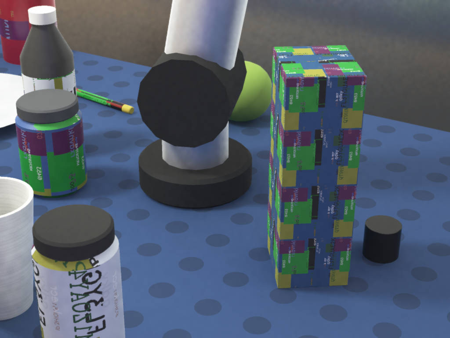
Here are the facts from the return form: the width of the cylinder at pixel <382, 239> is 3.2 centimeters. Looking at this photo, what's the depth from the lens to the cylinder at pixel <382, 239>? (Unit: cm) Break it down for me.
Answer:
Real span ≈ 3.2 cm (as stated)
Opposite edges: (364, 237), (400, 241)
Span in pixels = sqrt((400 - 364)^2 + (241 - 237)^2) = 36 px
Focal length ≈ 800 px
Distance from the camera = focal length * real span / span in pixels = 800 * 3.2 / 36 = 71.1 cm
